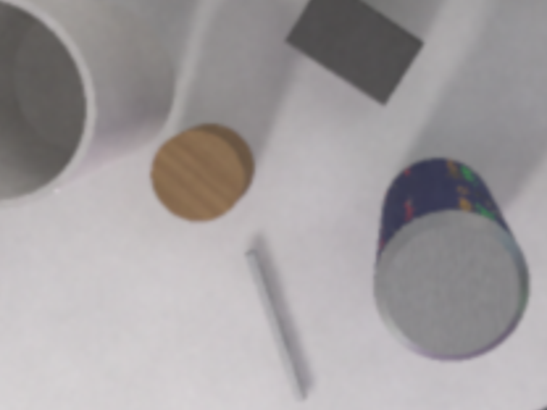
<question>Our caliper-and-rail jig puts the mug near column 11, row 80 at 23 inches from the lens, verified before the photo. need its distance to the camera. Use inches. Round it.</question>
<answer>Depth: 23 inches.</answer>
